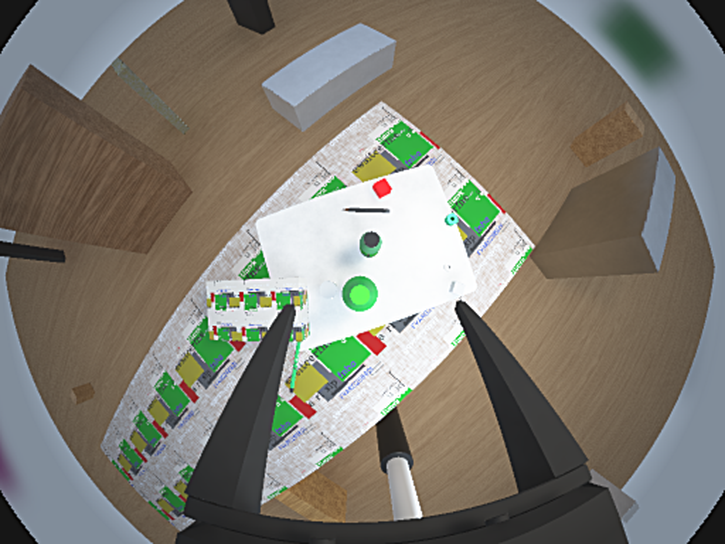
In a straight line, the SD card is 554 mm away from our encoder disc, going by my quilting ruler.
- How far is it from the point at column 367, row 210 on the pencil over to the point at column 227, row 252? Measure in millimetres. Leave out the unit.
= 369
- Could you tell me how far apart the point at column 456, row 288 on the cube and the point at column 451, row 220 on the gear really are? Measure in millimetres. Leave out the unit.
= 162
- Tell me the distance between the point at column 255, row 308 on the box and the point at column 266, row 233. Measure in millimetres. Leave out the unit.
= 195
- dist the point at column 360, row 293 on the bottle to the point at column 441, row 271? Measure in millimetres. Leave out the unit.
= 279
